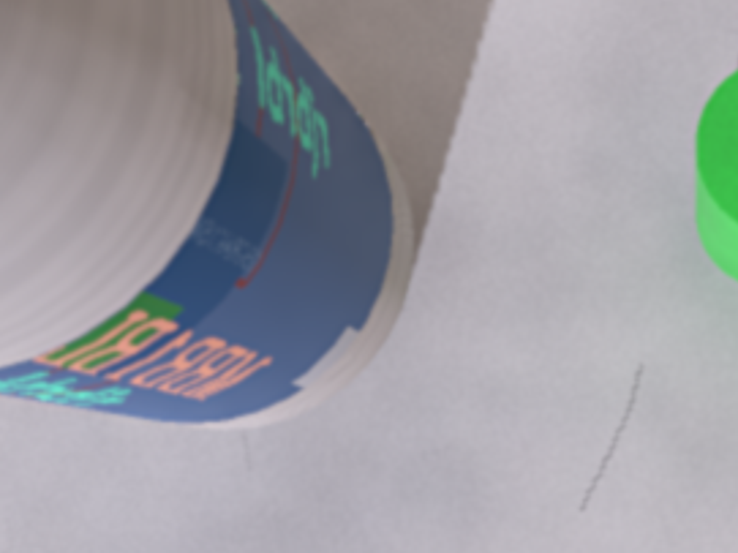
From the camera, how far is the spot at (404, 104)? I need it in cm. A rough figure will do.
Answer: Approx. 22 cm.
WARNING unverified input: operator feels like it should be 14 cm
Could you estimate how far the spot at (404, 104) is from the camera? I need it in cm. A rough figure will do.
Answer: Approx. 22 cm.
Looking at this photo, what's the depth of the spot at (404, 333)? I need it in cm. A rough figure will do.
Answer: Approx. 21 cm.
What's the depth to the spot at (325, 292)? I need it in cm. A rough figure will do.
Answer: Approx. 18 cm.
